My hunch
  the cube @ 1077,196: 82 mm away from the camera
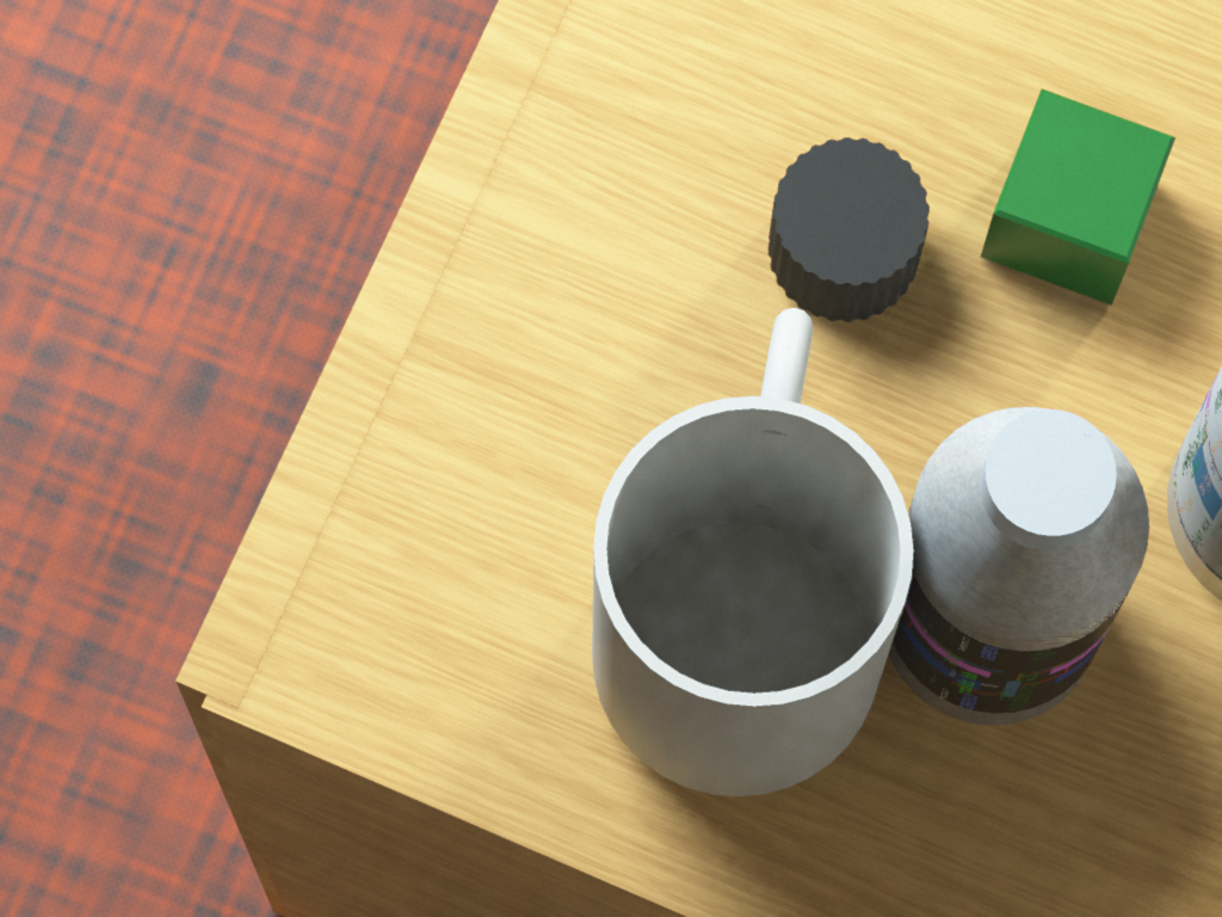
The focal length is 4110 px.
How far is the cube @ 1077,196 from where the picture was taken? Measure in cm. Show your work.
Physical size ~ 3.7 cm
Edge pixels: (1009, 171), (1144, 221)
Size in pixels = sqrt((1144 - 1009)**2 + (221 - 171)**2) = 144 px
Distance = focal length * physical size / size in pixels = 4110 * 3.7 / 144 = 105.6 cm
